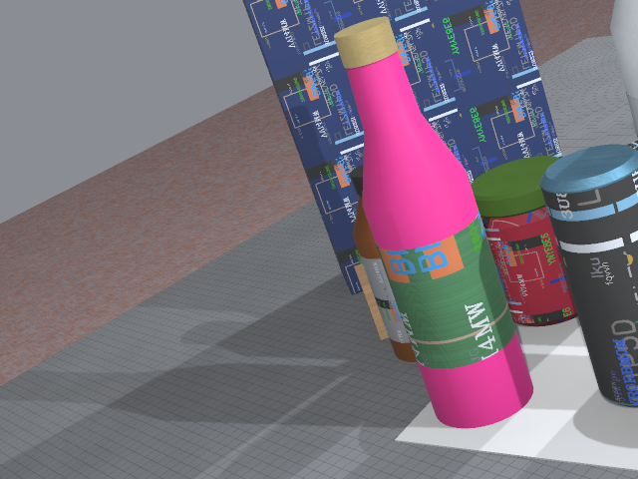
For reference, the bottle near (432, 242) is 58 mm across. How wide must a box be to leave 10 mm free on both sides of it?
78 mm.
